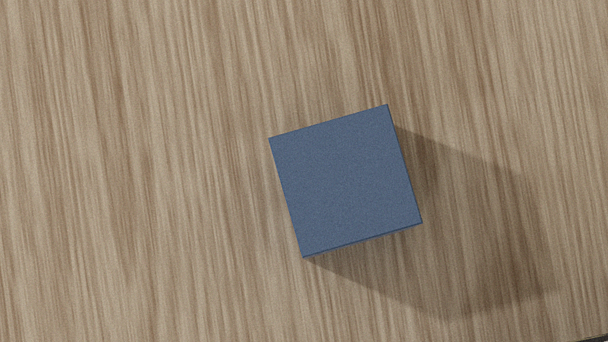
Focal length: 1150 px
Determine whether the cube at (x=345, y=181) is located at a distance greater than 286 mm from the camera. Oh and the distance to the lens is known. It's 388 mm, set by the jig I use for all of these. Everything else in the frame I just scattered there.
Yes
